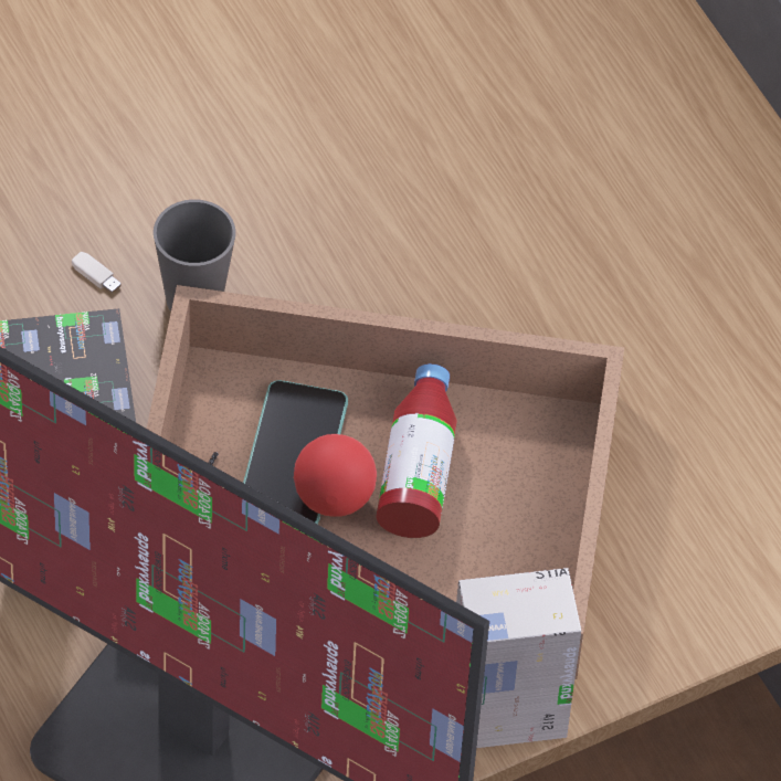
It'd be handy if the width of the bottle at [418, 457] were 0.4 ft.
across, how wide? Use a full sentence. The physical width of the bottle at [418, 457] comes out to 0.2 ft.
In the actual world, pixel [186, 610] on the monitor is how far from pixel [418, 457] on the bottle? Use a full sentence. Pixel [186, 610] on the monitor and pixel [418, 457] on the bottle are 1.2 ft apart.
